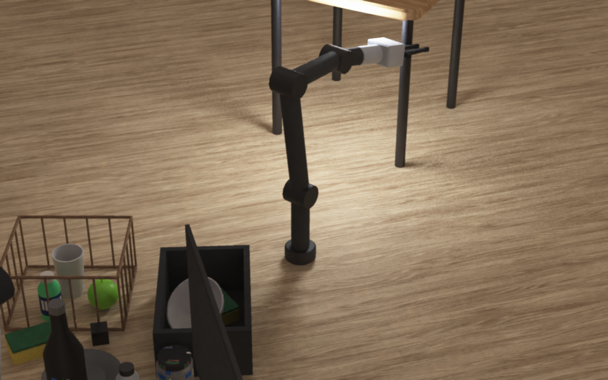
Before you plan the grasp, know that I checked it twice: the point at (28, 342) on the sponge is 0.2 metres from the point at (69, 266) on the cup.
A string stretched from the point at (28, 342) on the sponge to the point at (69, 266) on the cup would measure 0.2 metres.
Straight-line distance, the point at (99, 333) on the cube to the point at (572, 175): 1.3 metres.
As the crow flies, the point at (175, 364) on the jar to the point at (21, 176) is 1 metre.
